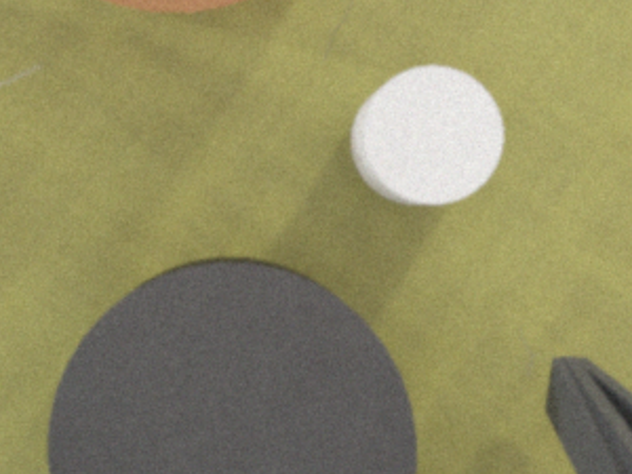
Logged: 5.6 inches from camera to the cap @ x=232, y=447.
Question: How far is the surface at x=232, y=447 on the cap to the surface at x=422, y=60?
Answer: 2.4 inches

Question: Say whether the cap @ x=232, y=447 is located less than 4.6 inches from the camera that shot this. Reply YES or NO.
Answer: NO

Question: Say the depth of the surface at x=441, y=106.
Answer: 5.9 inches

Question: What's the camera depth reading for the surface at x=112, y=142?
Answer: 6.3 inches

